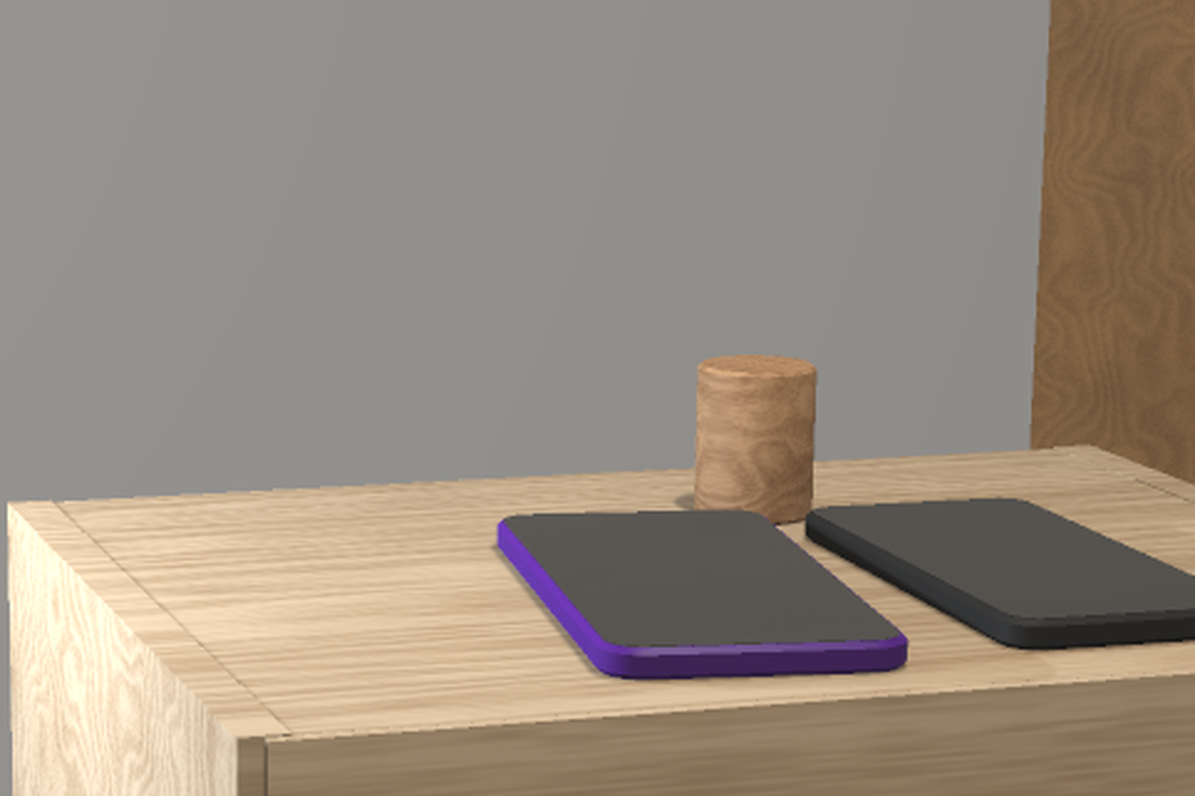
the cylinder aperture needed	34 mm
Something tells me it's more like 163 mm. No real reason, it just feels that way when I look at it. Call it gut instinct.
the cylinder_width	34 mm
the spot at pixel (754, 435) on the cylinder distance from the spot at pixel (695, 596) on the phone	129 mm
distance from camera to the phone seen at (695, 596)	914 mm
